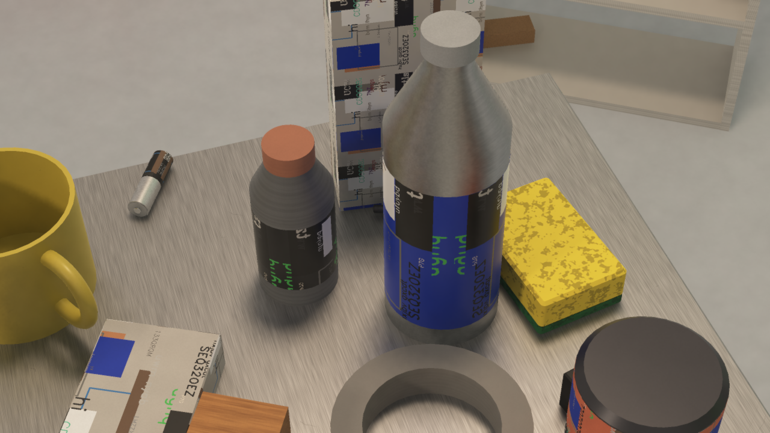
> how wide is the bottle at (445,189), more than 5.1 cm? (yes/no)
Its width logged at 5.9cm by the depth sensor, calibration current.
Yes
